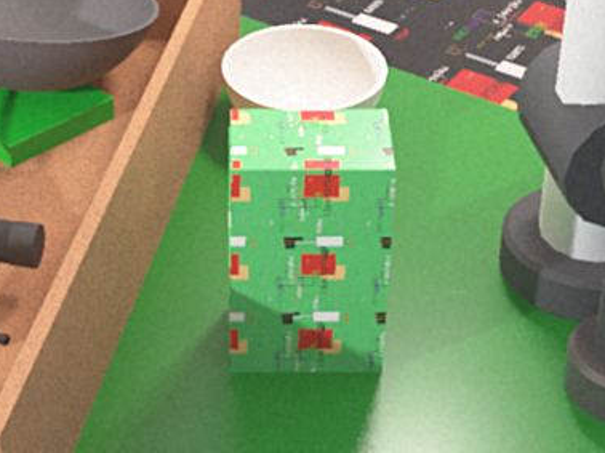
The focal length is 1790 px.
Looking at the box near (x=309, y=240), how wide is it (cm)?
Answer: 9.7
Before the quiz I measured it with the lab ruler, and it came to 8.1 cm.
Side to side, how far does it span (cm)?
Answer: 8.1
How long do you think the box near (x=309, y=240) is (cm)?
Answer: 14.2
